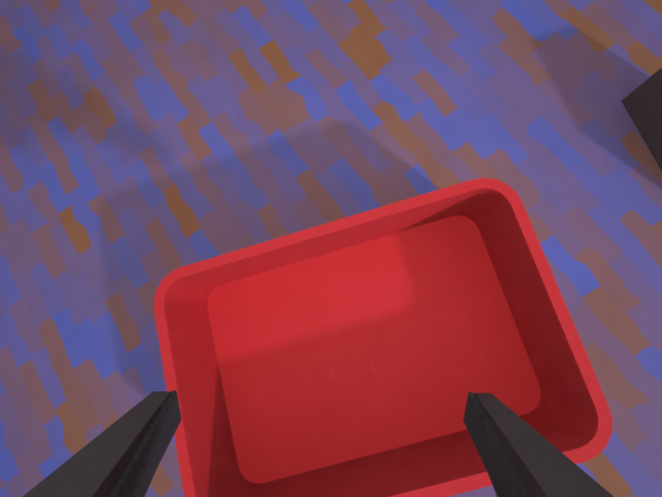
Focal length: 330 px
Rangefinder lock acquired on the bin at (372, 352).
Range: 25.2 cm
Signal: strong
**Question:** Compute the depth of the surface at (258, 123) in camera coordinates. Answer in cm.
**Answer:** The camera is 30.3 cm from the surface at (258, 123).

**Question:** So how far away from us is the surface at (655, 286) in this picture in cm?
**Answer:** It's 24.3 cm away.

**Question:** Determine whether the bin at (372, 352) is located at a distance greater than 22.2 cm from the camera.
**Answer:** Yes.

